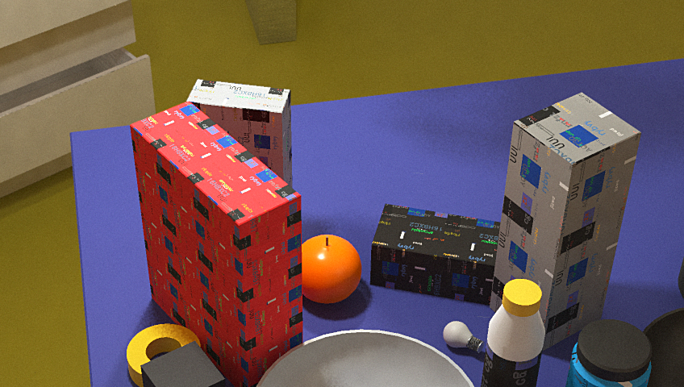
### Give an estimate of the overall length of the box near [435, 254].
0.115 meters

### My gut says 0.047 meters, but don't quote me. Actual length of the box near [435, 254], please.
0.115 meters

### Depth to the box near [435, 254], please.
1.088 meters

